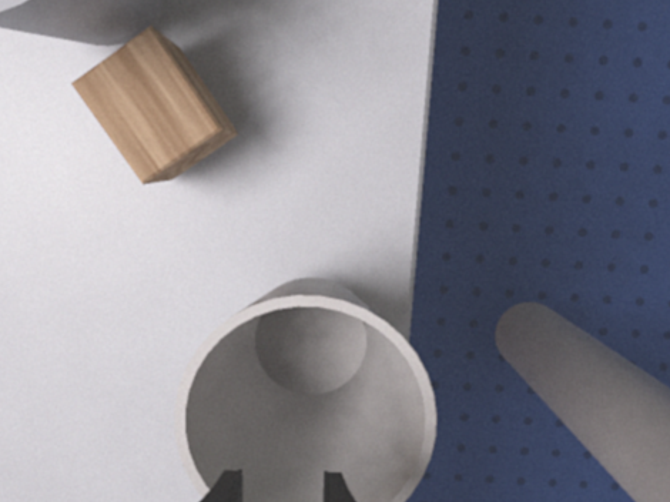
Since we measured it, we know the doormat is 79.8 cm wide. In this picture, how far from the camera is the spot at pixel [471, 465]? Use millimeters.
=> 934 millimeters
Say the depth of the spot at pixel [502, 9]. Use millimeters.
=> 851 millimeters
